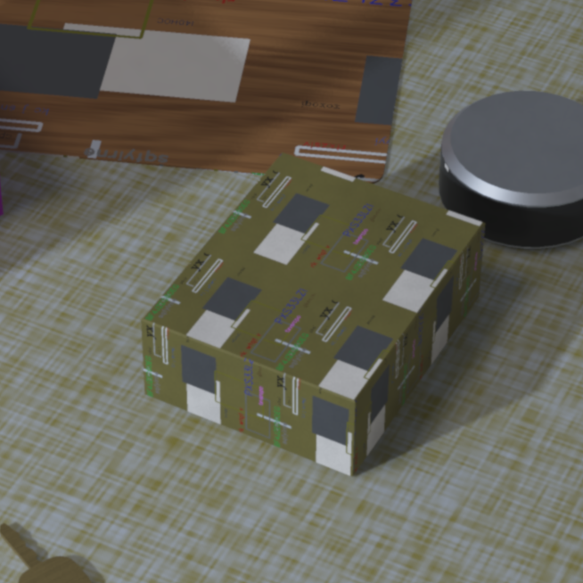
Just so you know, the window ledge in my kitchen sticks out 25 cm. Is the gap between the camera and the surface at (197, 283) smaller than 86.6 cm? Nope
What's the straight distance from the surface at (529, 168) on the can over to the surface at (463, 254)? Straight-line distance, the surface at (529, 168) on the can to the surface at (463, 254): 8 cm.
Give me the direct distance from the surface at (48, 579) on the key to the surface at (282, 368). From the surface at (48, 579) on the key to the surface at (282, 368) it is 13.3 cm.
